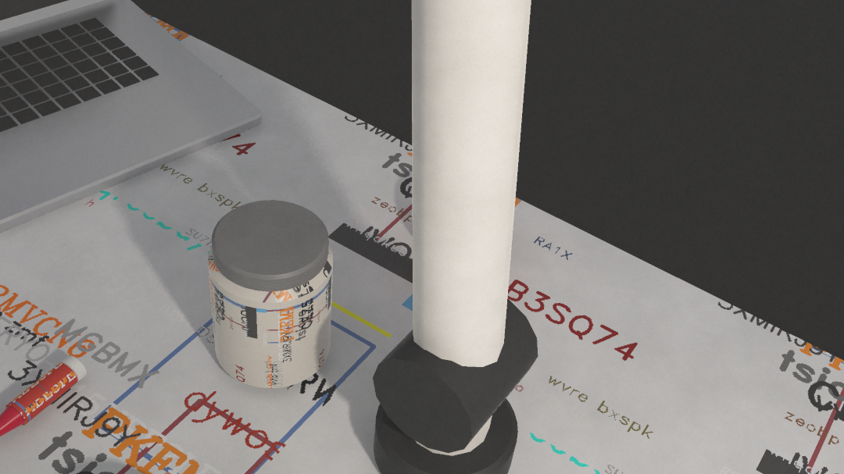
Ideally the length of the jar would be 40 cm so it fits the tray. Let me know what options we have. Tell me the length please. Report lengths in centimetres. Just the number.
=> 13.1
